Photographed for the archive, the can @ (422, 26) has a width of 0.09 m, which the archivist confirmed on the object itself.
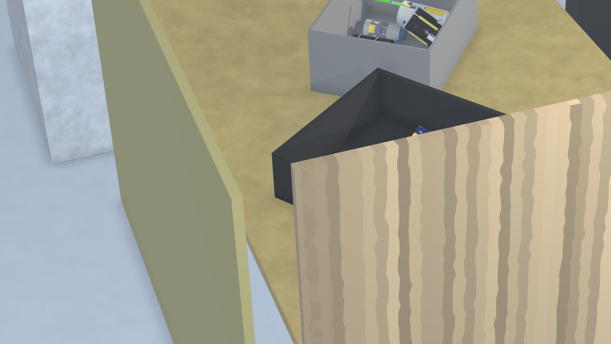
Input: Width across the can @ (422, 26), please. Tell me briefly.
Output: It's 0.09 m, as stated.
